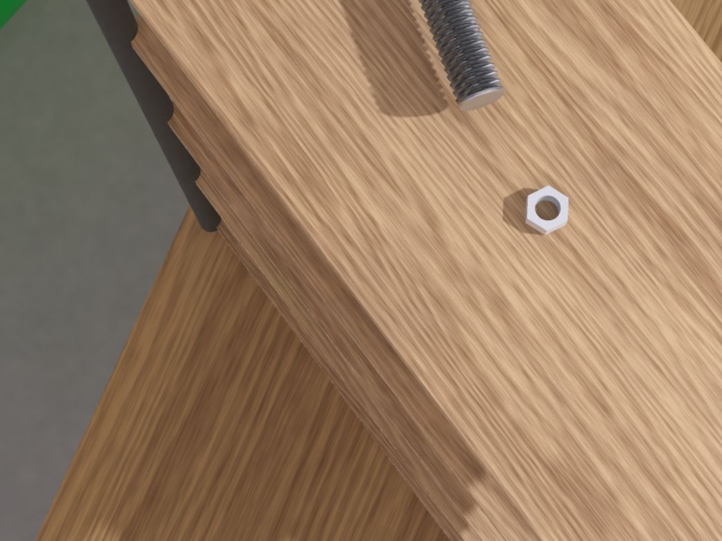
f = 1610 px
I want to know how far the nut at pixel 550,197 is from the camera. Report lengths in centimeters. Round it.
Maybe 64 cm.
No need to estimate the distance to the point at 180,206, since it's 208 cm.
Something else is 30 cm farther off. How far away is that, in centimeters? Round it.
That comes to 238 cm.
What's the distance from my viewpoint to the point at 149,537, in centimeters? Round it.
That's 120 cm.
